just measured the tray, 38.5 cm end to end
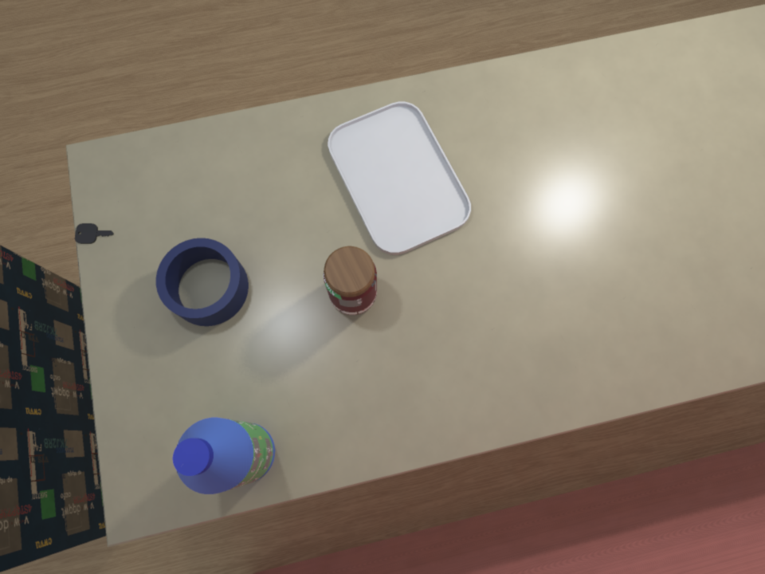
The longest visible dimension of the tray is 38.5 cm.
